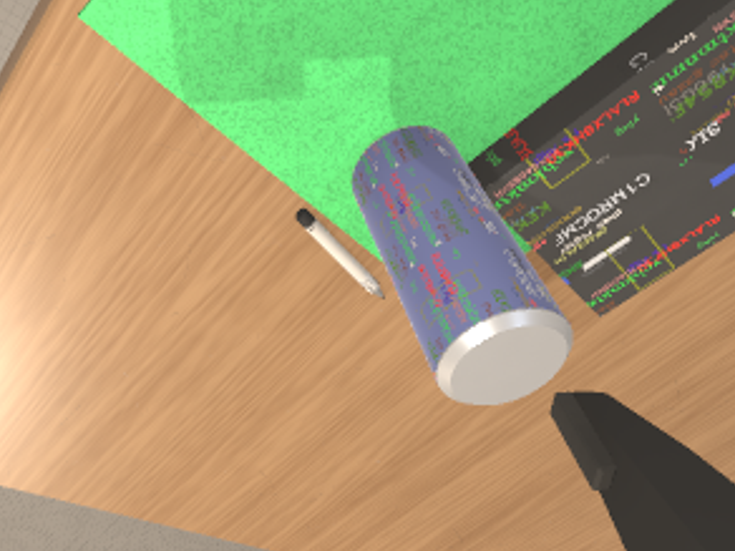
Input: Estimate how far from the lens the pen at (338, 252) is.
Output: Approximately 424 mm
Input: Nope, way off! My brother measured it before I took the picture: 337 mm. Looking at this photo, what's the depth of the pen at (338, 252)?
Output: 337 mm
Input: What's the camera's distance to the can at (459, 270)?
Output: Approximately 250 mm
